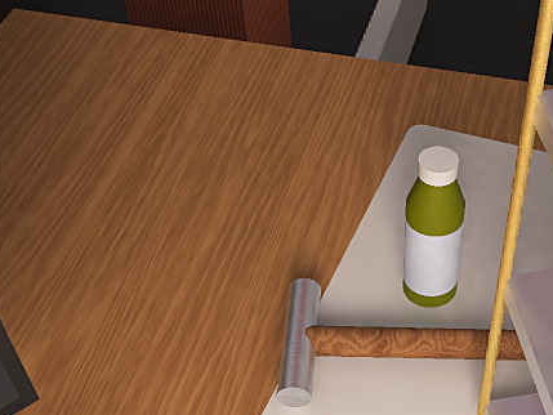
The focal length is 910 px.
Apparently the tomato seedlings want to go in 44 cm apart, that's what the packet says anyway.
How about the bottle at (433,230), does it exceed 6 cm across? no
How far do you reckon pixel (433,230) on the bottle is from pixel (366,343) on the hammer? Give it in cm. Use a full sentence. From pixel (433,230) on the bottle to pixel (366,343) on the hammer it is 10.4 cm.
